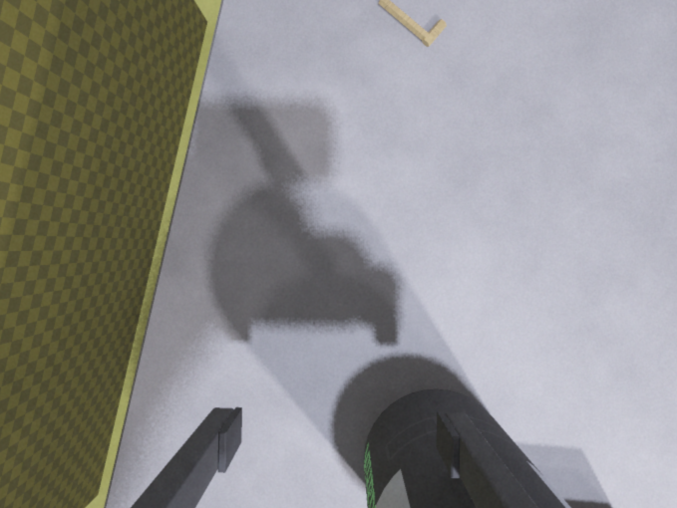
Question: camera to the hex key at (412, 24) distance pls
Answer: 22.1 centimeters

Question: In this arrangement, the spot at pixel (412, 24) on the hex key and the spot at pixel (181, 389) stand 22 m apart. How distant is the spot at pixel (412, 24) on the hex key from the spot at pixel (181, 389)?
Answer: I think there's been a mix-up: it looks like 22.4 centimeters, not 22 m.

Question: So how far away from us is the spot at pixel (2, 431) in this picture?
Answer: 66.2 centimeters

